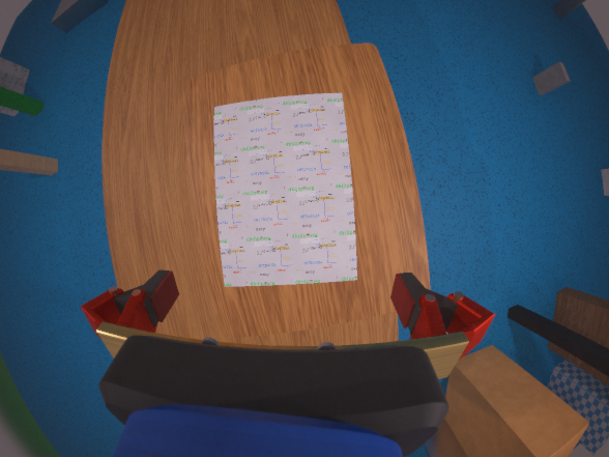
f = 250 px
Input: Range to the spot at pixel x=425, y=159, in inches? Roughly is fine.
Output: Approximately 41 inches
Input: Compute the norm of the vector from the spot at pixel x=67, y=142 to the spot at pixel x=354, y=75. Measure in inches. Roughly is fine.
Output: Approximately 72 inches
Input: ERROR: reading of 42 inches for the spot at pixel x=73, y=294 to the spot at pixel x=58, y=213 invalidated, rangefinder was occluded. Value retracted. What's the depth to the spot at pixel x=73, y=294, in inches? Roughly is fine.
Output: Approximately 45 inches
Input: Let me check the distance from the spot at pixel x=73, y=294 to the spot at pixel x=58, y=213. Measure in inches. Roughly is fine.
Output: Approximately 22 inches
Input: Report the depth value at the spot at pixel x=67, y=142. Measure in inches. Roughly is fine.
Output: Approximately 42 inches
